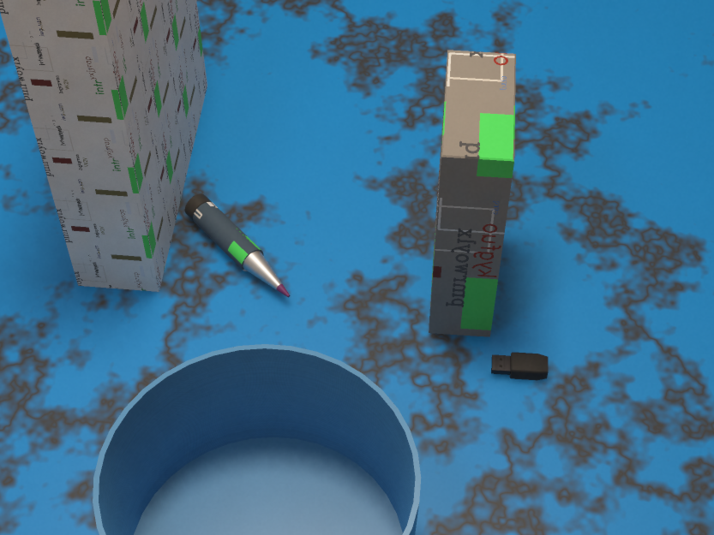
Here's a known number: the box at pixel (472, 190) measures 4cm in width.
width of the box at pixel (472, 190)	4cm
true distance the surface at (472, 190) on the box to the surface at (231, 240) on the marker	20.3cm
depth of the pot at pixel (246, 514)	76.6cm
